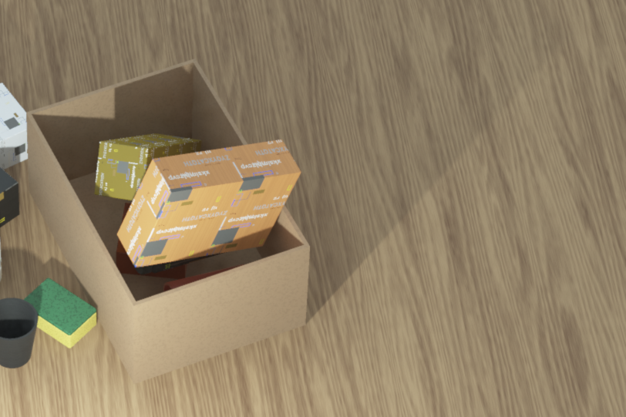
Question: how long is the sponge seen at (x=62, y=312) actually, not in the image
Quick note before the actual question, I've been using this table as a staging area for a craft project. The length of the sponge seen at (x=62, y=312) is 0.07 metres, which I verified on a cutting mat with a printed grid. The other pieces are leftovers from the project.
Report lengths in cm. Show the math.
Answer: True size = 7.0 cm (from the question)
So the length is 7.0 cm.
